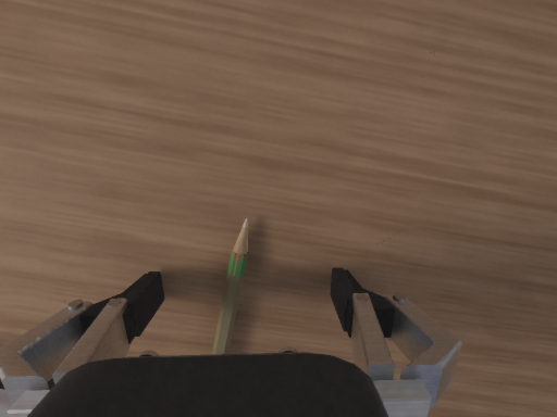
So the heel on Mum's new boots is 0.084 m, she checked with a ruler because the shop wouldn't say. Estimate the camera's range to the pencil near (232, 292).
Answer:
In camera coordinates, the pencil near (232, 292) has a depth of 0.117 m.
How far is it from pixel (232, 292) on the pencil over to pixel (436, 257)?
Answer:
The vector from pixel (232, 292) on the pencil to pixel (436, 257) has a length of 0.107 m.
